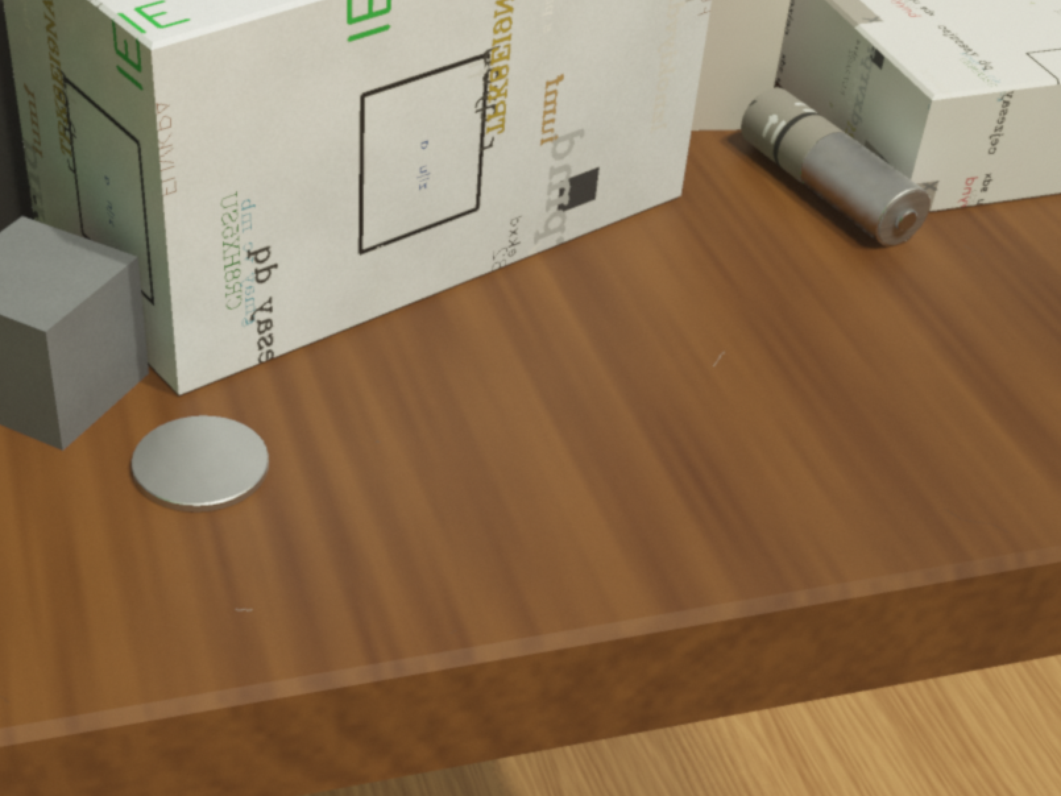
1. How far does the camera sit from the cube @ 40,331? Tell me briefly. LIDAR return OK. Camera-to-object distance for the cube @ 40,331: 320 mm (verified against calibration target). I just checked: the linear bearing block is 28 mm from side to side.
320 mm.
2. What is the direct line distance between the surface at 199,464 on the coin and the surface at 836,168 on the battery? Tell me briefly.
Straight line: 180 mm.
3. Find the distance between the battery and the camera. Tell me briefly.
399 mm from the camera.
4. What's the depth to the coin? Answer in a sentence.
That's 332 mm.
